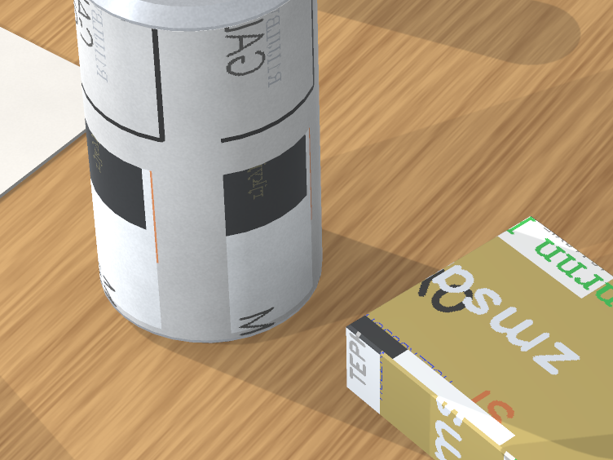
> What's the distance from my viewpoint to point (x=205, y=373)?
~786 millimeters
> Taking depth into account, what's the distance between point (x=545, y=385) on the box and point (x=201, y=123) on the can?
~117 millimeters
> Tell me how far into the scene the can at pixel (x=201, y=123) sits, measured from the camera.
~734 millimeters
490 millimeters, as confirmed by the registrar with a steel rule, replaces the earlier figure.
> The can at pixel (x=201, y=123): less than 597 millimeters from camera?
yes
